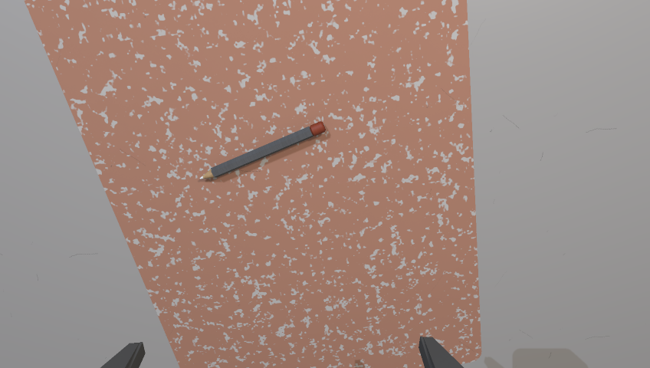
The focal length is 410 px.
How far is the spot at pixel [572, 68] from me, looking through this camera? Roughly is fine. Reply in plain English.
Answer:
0.26 m or so.
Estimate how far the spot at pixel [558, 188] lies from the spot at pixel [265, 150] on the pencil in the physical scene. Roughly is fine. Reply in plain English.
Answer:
Somewhere around 0.21 m.
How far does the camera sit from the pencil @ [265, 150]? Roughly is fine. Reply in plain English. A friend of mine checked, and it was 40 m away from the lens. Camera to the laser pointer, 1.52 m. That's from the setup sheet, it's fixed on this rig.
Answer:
It looks closer to 0.27 m, so I'd double-check that 40 m.
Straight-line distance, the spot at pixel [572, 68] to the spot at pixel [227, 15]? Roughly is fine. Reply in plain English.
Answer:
Roughly 0.22 m.
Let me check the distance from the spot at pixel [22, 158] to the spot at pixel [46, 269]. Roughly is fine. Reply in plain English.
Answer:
Roughly 0.09 m.
